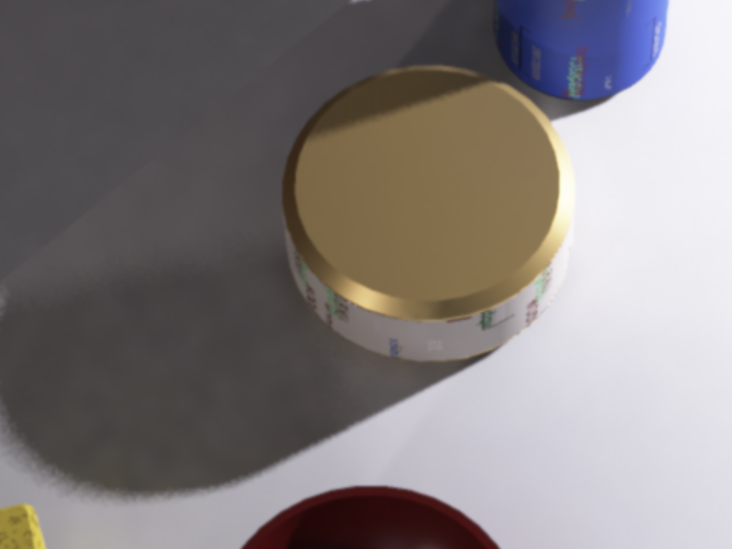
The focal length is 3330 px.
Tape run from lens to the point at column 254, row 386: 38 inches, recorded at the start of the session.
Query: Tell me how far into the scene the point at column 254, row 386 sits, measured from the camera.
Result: No need to estimate: it's 38 inches.
